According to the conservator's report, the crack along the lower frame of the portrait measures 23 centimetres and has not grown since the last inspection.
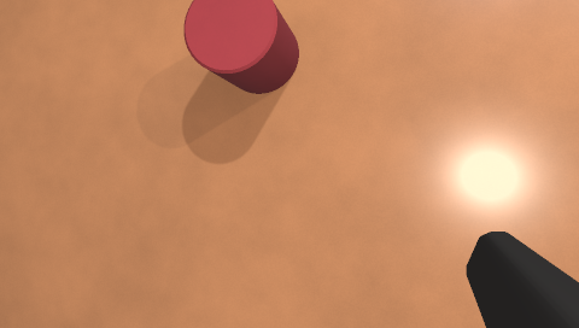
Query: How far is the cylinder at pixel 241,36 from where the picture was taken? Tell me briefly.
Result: It's roughly 21 centimetres from the lens.
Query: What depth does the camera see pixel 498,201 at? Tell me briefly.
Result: Close to 25.3 centimetres.
